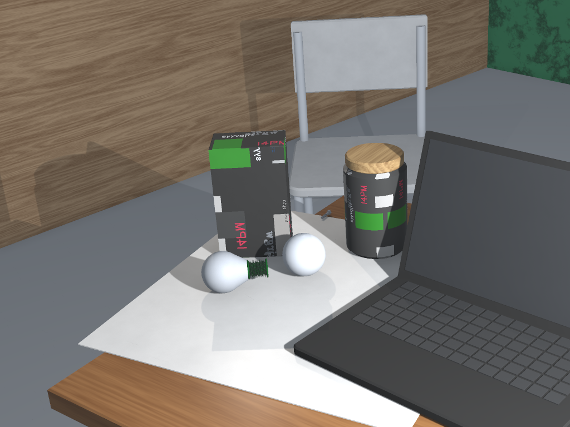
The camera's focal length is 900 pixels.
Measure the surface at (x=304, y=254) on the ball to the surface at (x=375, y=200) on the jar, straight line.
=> About 4.6 in
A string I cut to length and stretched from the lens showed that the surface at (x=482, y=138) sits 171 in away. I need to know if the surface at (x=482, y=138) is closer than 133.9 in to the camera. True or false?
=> False
